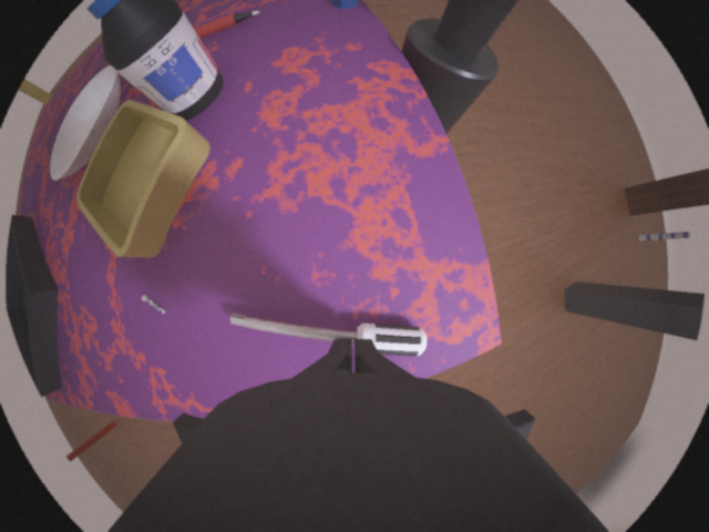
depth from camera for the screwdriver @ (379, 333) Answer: The screwdriver @ (379, 333) sits 5.1 in from the camera.
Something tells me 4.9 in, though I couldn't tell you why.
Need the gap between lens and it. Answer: The range from the camera to the screwdriver @ (379, 333) is 5.1 in.
